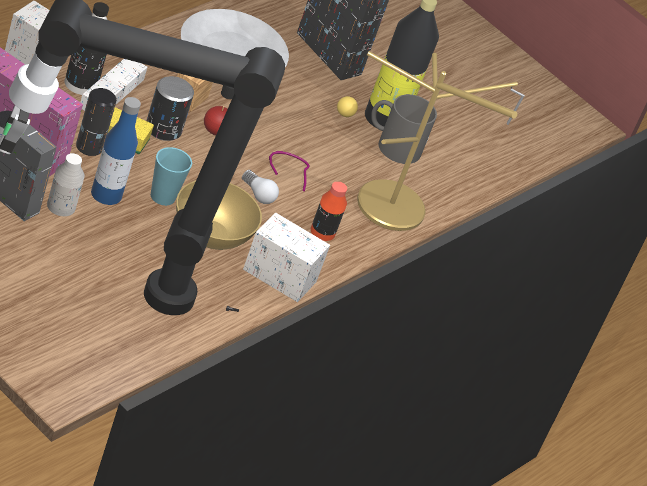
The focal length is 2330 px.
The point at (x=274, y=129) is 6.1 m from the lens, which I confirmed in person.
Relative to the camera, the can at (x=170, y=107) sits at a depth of 5.9 m.
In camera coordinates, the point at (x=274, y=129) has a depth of 6.1 m.
